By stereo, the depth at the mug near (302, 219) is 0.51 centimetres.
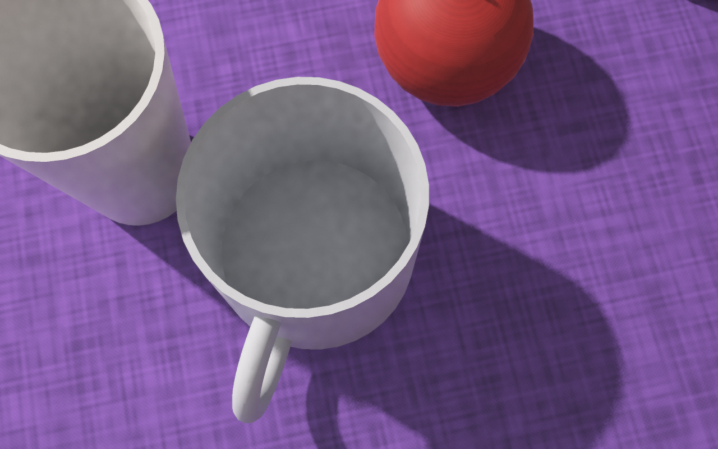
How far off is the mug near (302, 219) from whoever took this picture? 0.51 centimetres can't be right. It looks like about 37.1 centimetres.
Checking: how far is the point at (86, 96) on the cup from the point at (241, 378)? around 15 centimetres
